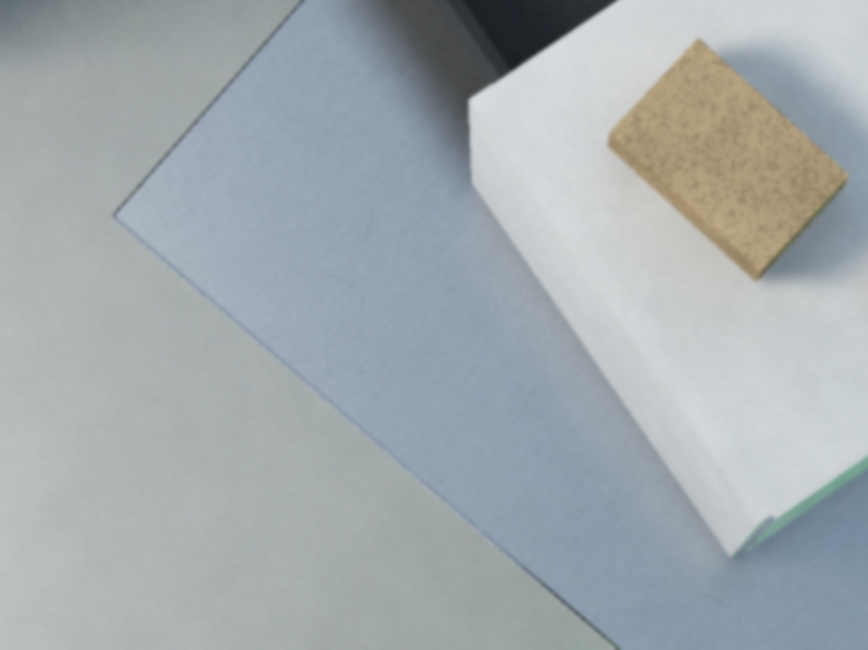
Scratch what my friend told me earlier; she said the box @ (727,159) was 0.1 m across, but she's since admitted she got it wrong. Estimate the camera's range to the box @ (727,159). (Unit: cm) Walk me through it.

Real size ≈ 8.7 cm
Edge pixels: (678, 212), (774, 107)
Size in pixels = √((774 − 678)² + (212 − 107)²) = 142 px
Focal length ≈ 4480 px
Distance = focal length × real size / size in pixels = 4480 × 8.7 / 142 = 274.5 cm
